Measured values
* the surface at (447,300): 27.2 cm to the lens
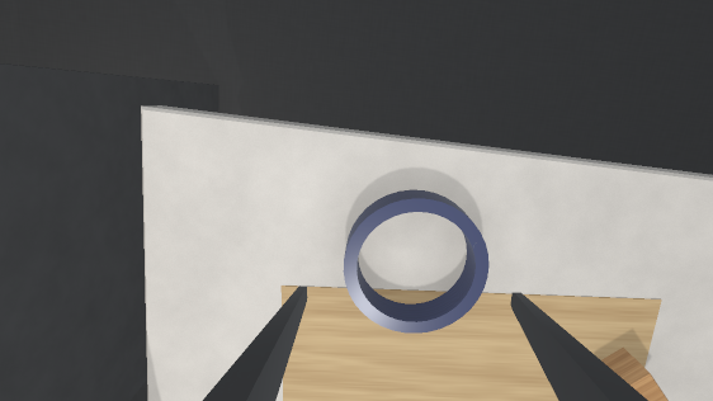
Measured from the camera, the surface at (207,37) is 103.1 cm away.
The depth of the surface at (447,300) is 27.2 cm.
